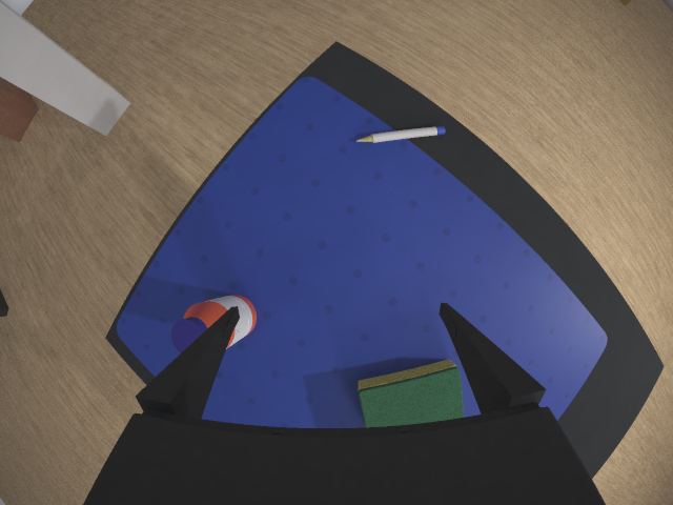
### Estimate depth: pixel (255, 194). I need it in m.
~0.335 metres.

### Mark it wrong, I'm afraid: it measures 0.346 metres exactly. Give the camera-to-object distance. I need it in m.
0.346 metres.

